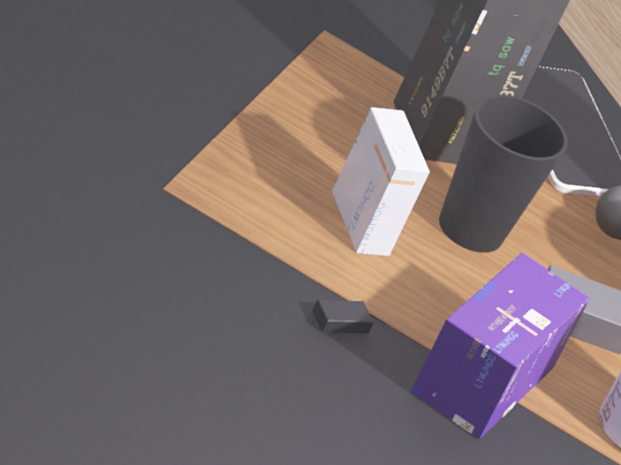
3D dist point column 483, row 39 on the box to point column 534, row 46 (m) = 0.04
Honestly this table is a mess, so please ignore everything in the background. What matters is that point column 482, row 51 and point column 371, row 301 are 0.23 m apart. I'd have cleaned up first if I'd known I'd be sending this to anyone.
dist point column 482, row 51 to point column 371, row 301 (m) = 0.23
